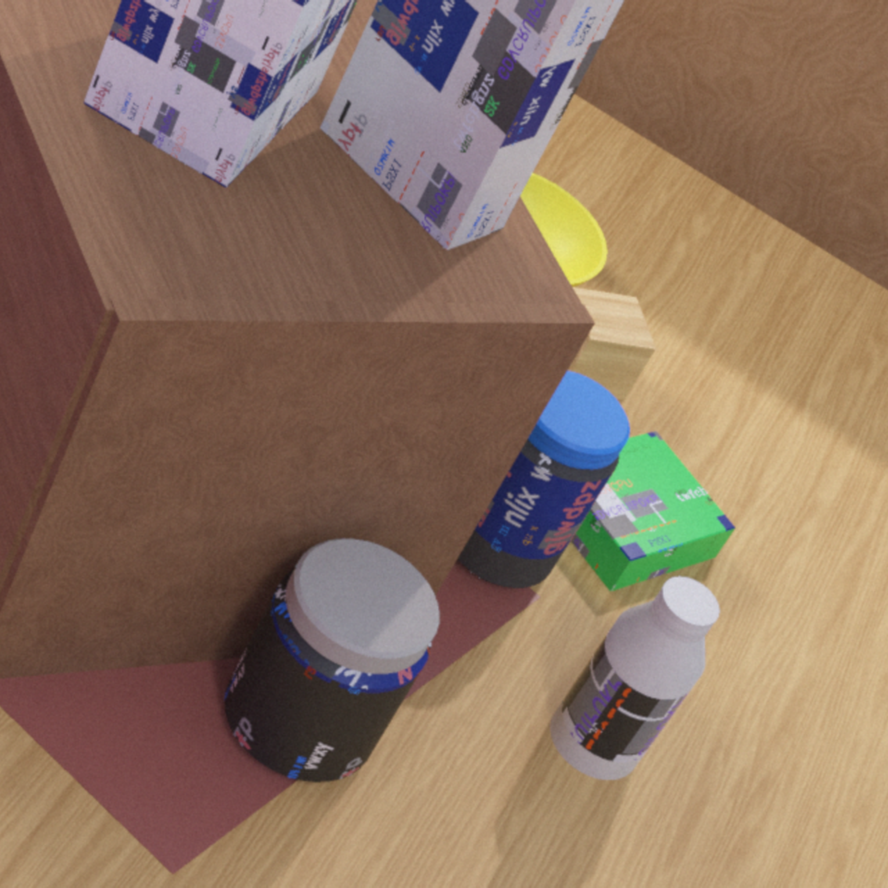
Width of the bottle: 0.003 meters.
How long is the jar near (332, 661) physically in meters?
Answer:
Looks like 0.115 meters.
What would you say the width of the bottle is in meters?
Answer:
It looks closer to 0.048 meters, so I'd double-check that 0.003 meters.
